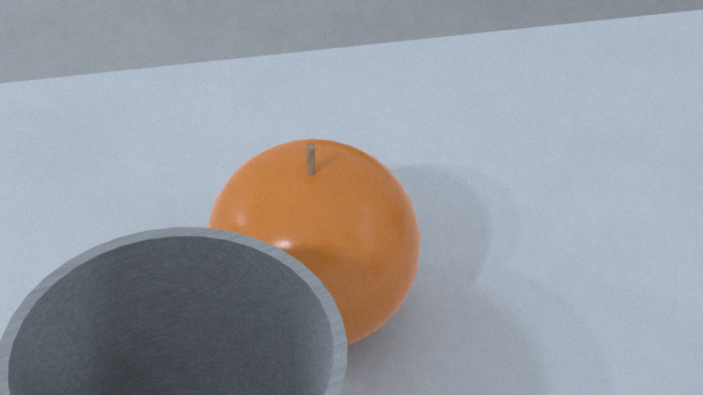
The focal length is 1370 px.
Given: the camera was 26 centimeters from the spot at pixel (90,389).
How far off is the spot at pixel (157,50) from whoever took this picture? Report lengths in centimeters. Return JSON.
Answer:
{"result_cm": 116.6}
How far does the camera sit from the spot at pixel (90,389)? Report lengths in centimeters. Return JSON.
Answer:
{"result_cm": 26}
